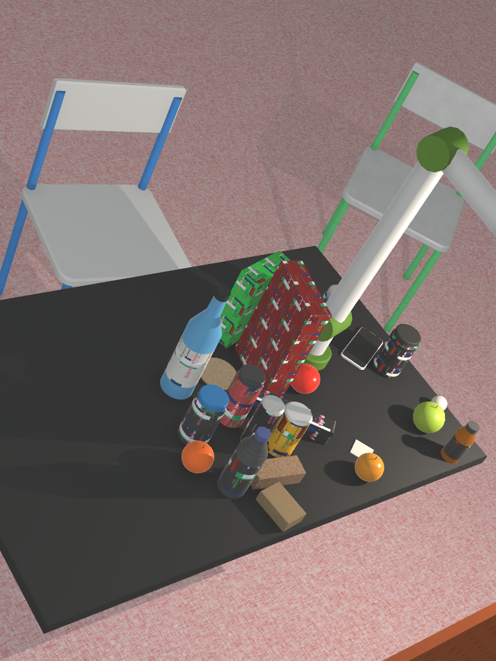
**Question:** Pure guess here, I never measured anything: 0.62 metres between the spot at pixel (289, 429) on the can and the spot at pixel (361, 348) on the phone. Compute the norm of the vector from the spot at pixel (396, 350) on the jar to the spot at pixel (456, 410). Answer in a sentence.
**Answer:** A straight line from the spot at pixel (396, 350) on the jar to the spot at pixel (456, 410) would be 1.52 metres long.

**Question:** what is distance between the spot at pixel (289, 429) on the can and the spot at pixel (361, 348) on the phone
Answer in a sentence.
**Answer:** The straight-line distance between the spot at pixel (289, 429) on the can and the spot at pixel (361, 348) on the phone is 0.49 metres.

